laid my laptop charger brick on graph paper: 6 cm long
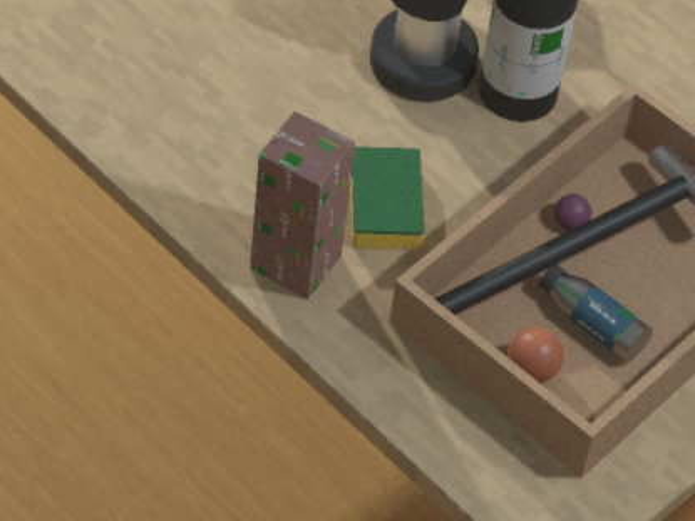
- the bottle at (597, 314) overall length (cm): 13
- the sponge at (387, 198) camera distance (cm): 291
